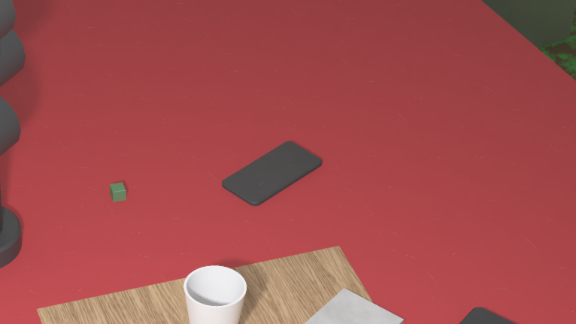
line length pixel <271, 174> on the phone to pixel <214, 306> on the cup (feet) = 1.3
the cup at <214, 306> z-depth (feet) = 7.3
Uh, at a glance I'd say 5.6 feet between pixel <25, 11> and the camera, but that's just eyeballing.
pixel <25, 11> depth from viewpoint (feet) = 9.5
